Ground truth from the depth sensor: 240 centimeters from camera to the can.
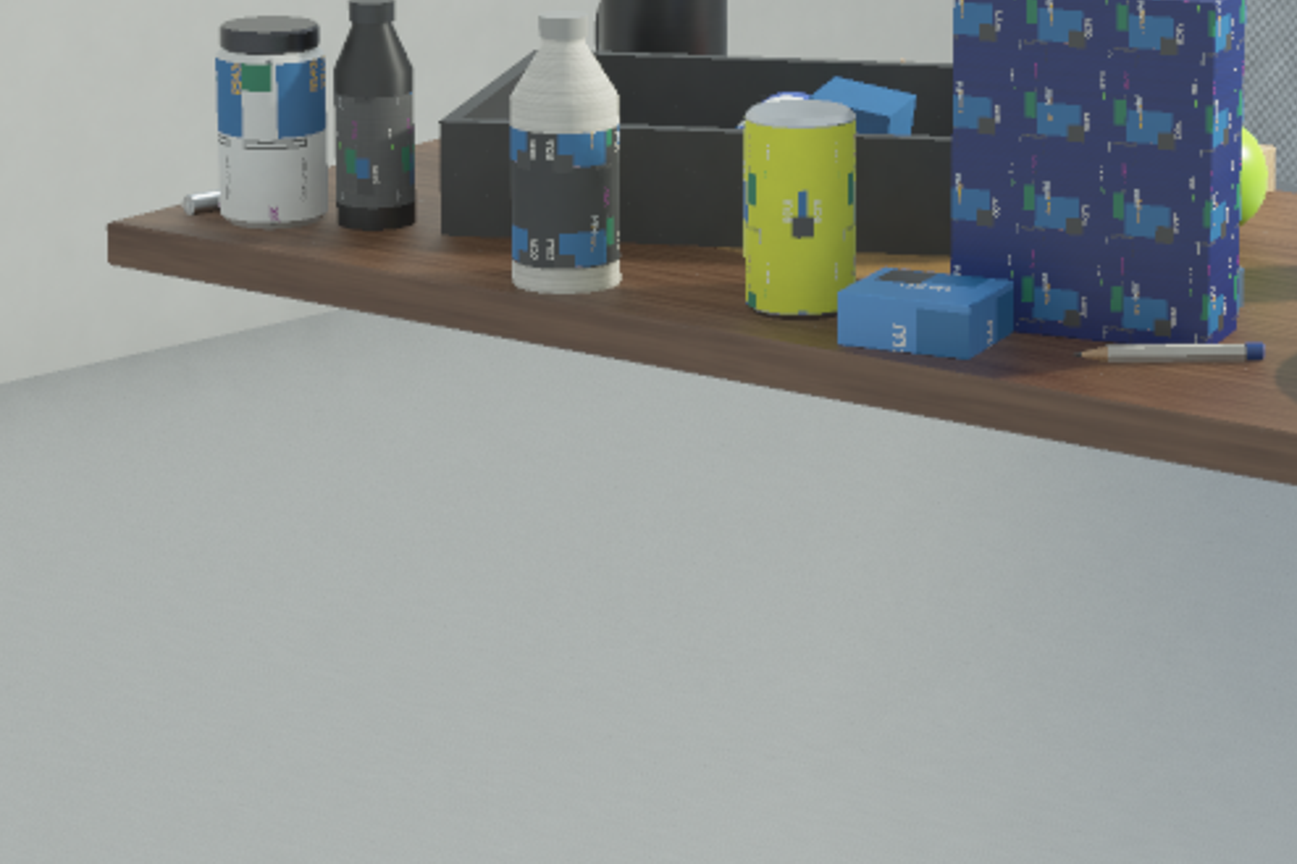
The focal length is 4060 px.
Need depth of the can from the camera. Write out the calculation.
Depth ≈ 240.0 cm (from the question)
So the depth is 240.0 cm.
